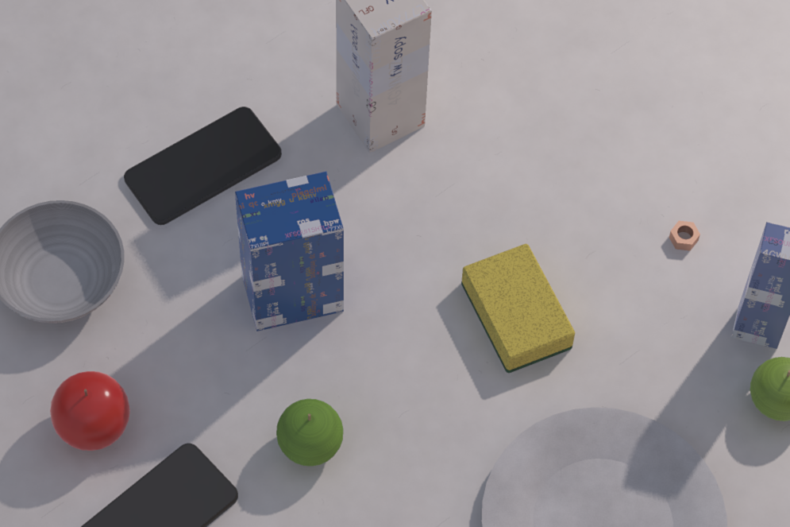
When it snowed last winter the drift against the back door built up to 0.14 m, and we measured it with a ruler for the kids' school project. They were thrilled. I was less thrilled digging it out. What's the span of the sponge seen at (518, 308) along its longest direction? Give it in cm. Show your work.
Depth ≈ 216.3 cm
Endpoints: (491, 256), (544, 359)
Apparent span = √((544 − 491)² + (359 − 256)²) = 116 px
Focal length ≈ 2220 px
Physical span = depth × apparent span ÷ focal length = 216.3 × 116 ÷ 2220 = 11.3 cm
